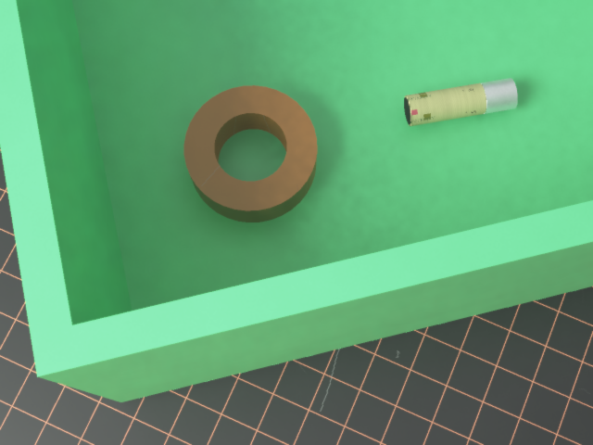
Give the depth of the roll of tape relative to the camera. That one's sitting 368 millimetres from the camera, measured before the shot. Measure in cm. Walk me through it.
Depth ~ 36.8 cm (given)
Answer: 36.8 cm
